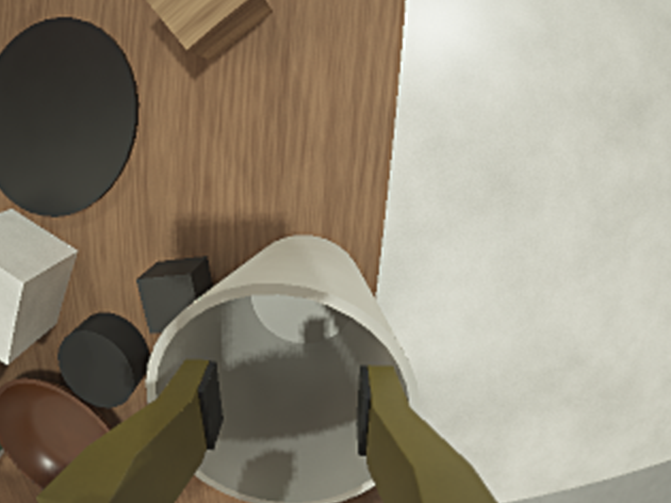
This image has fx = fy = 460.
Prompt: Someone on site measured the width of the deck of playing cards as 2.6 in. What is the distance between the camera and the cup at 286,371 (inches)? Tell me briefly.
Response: About 7.7 in.

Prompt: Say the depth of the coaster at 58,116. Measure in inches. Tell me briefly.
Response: It's about 7.4 in away.

